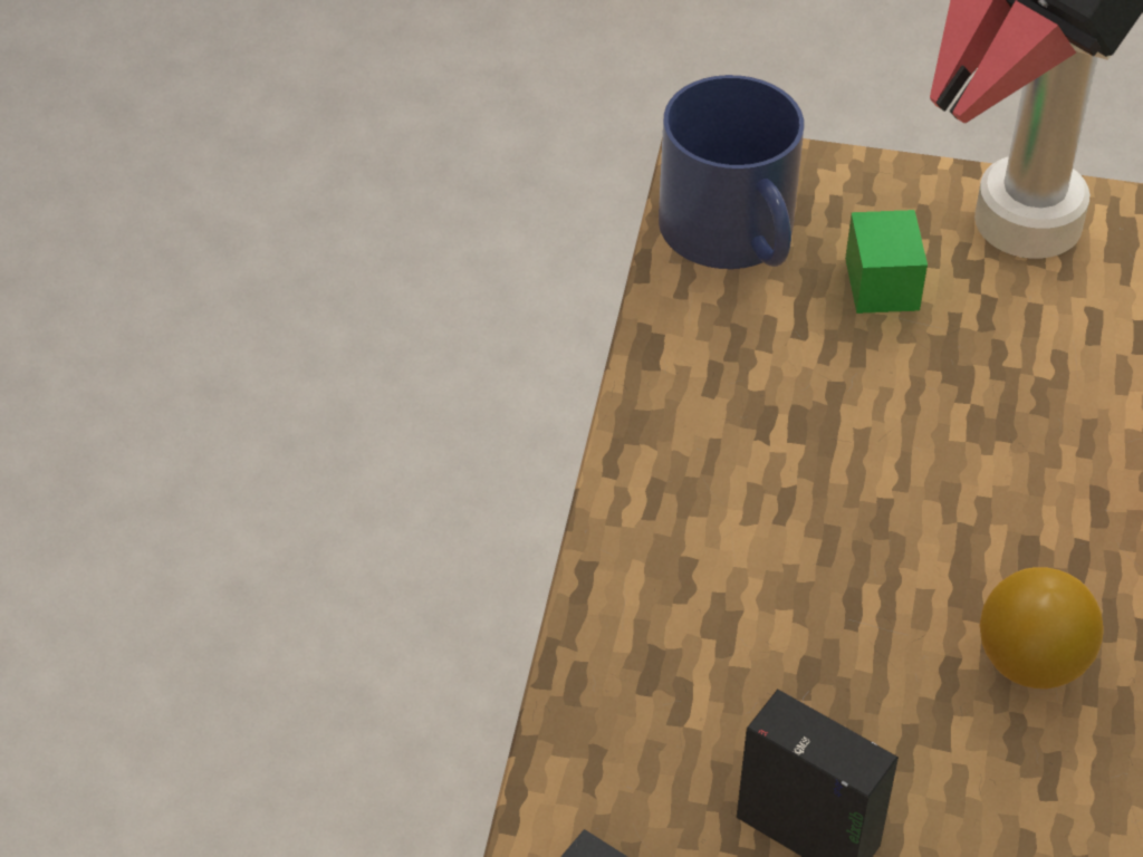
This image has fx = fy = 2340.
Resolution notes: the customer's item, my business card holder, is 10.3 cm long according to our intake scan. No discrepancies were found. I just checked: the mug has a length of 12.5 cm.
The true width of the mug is 8.8 cm.
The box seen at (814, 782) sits 117 cm from the camera.
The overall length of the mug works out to 12.5 cm.
